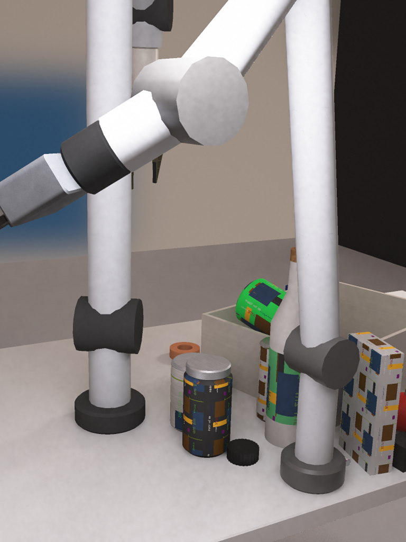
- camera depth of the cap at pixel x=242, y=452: 95 centimetres
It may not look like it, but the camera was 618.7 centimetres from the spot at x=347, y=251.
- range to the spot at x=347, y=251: 618.7 centimetres
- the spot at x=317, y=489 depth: 87.9 centimetres
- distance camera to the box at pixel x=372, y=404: 91.5 centimetres
